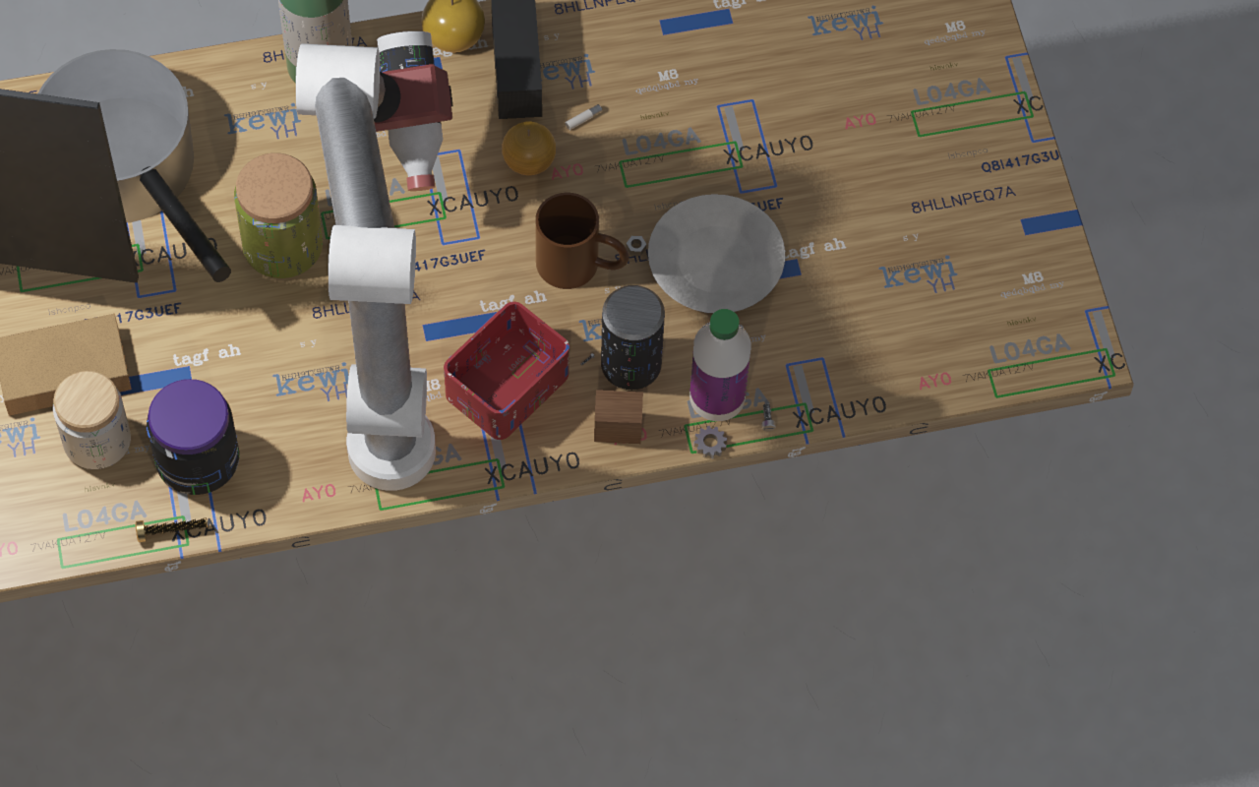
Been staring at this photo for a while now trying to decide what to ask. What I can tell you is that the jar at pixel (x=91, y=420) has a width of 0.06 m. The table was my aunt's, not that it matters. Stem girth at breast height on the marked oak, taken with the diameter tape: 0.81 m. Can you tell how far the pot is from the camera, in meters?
3.16 m from the camera.
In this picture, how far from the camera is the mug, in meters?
The camera is 3.12 m from the mug.
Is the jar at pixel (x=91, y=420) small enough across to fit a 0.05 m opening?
No
